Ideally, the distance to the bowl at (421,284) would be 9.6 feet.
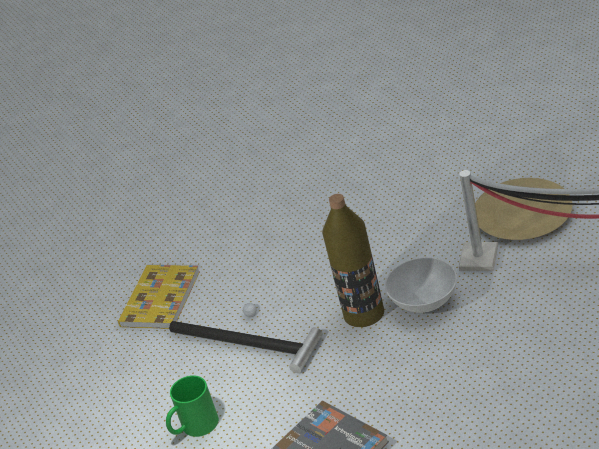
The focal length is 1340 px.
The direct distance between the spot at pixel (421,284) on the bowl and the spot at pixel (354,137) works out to 2 feet.
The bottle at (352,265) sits 8.8 feet from the camera.
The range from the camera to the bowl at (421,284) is 9.4 feet.
